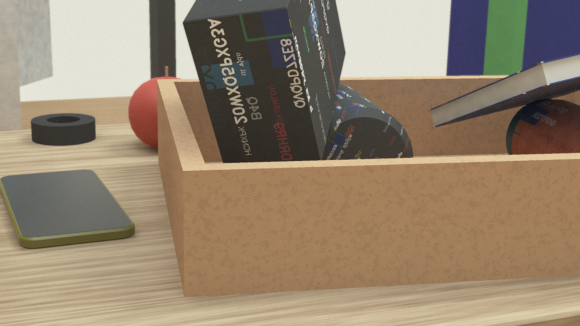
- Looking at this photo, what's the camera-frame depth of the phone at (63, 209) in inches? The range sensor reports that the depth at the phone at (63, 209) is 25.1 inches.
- 25.1 inches.
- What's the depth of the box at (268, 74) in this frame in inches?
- 21.7 inches.
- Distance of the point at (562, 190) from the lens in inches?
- 21.3 inches.
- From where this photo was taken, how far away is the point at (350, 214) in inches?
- 20.4 inches.
